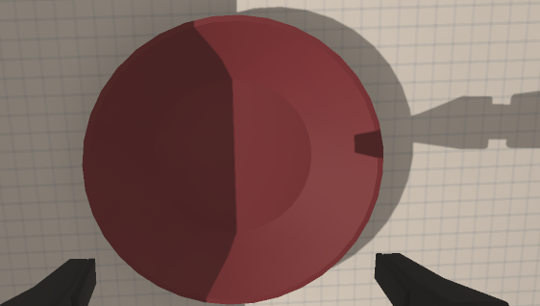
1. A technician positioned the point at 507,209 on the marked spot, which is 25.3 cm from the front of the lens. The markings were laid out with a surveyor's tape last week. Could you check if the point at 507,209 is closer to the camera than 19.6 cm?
no
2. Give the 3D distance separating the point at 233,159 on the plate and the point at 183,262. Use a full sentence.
Measured in 3D, the distance from the point at 233,159 on the plate to the point at 183,262 is 4.9 cm.
